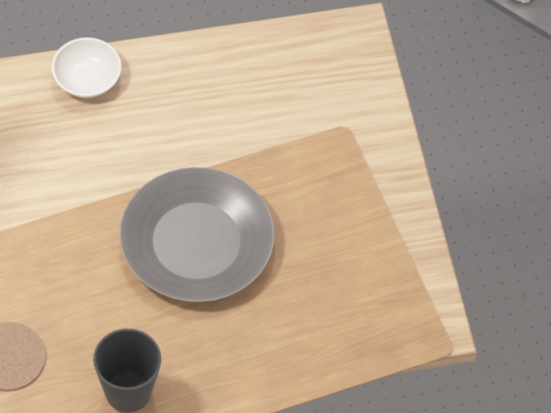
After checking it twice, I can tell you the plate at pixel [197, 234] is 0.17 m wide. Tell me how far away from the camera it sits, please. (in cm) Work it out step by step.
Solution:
Real size ≈ 17.0 cm (given)
Edge pixels: (119, 230), (273, 238)
Apparent size = √((273 − 119)² + (238 − 230)²) = 154 px
Focal length ≈ 2250 px
Depth = focal length × real size ÷ apparent size = 2250 × 17.0 ÷ 154 = 248.4 cm
